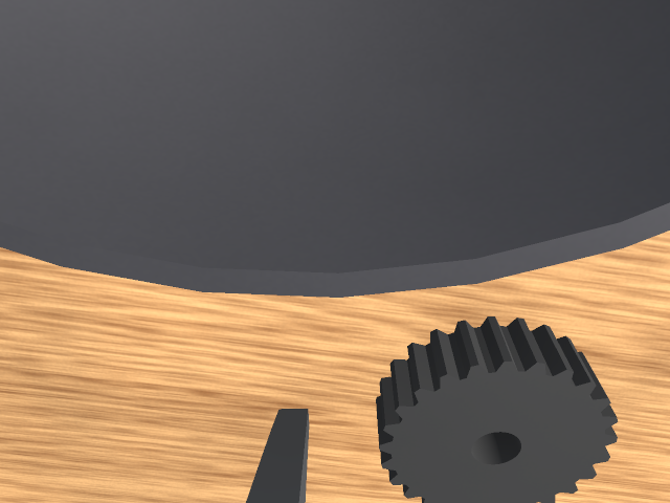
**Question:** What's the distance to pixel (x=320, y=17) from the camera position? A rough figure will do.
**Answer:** Roughly 8cm.

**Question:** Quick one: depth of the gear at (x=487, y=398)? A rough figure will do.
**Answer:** Roughly 12cm.

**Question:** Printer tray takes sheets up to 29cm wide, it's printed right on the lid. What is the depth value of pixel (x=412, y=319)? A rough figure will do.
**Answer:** Roughly 13cm.

